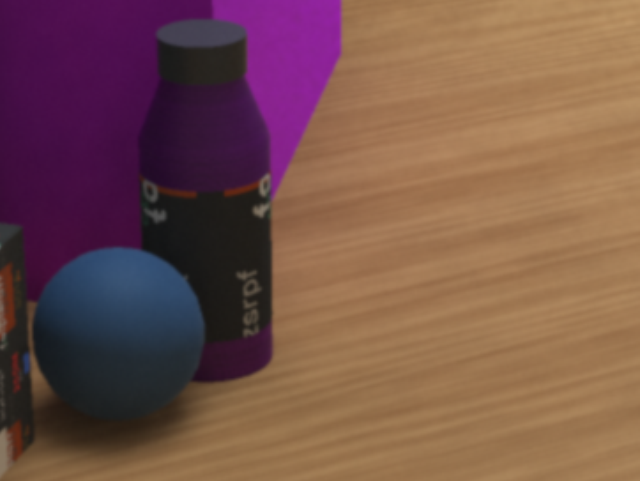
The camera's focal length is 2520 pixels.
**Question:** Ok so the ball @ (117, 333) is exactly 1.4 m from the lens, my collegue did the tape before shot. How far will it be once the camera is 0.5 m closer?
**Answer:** That comes to 0.9 m.

